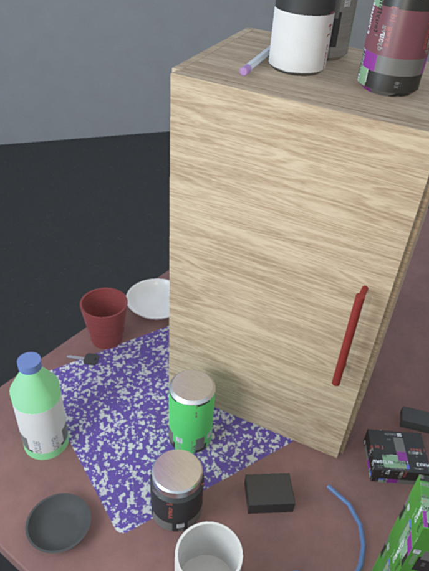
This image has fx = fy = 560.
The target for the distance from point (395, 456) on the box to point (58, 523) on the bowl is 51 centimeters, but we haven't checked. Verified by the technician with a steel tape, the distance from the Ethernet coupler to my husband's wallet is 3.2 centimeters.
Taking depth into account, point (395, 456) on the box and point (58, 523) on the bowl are 48.8 centimeters apart.
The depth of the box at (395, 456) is 83.1 centimeters.
